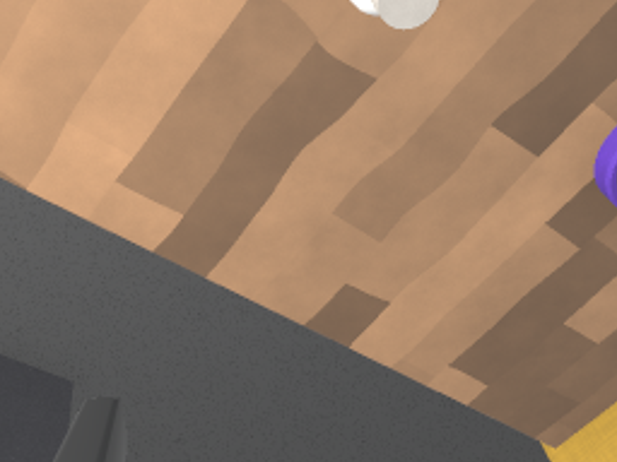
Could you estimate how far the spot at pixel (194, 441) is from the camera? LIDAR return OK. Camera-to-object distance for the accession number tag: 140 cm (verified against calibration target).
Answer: 162.1 cm, roughly.
